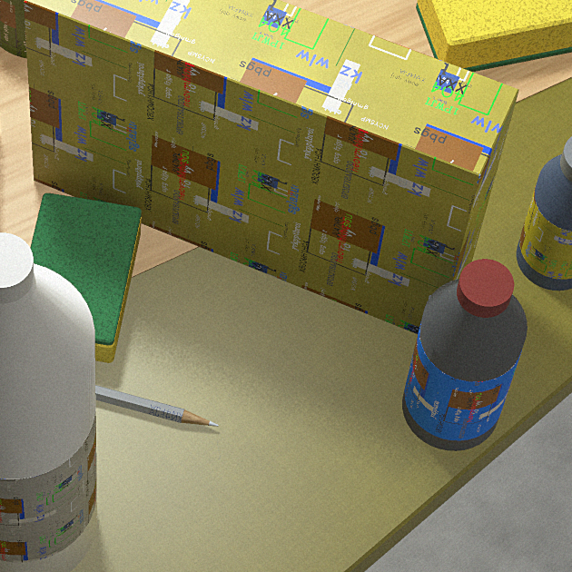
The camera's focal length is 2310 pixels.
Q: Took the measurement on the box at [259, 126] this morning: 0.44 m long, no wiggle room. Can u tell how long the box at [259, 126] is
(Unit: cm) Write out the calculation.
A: Actual span = 44.0 cm (from the question)
Answer: 44.0 cm
